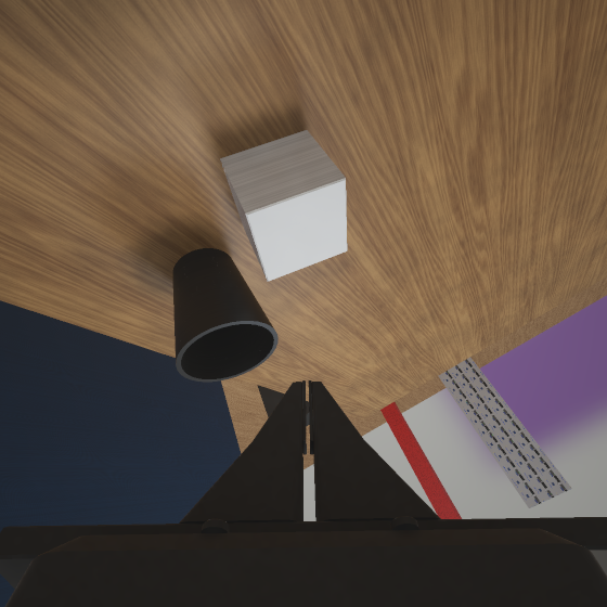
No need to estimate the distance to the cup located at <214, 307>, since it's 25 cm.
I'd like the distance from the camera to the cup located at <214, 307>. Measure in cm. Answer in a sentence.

That's 25 cm.

